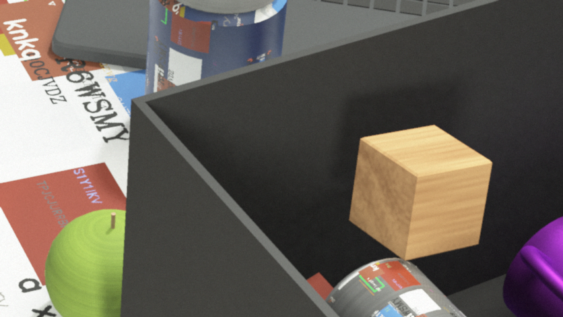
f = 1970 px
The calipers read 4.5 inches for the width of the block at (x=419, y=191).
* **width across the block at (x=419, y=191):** 4.5 inches
